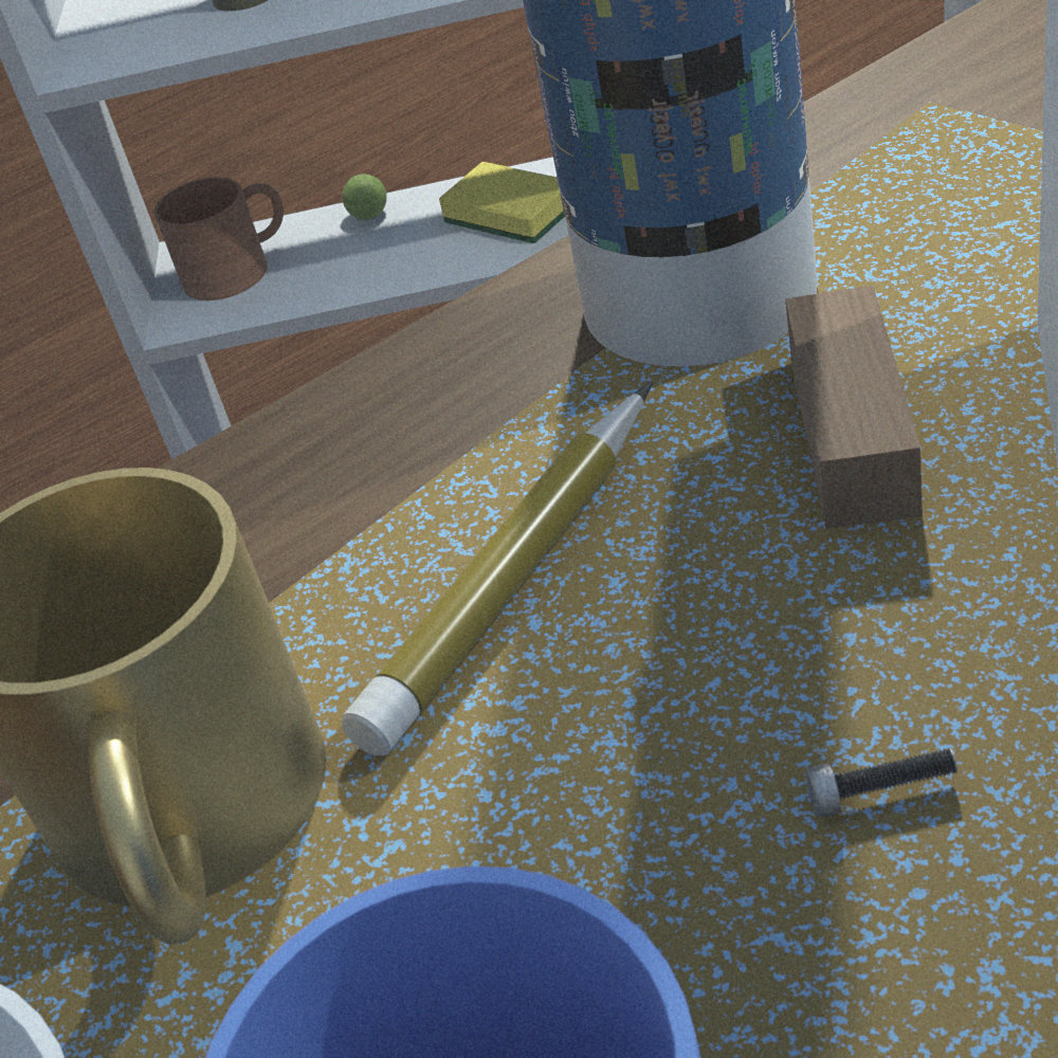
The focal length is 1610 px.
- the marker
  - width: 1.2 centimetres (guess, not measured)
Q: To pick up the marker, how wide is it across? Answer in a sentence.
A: The physical width of the marker comes out to 1.4 centimetres.
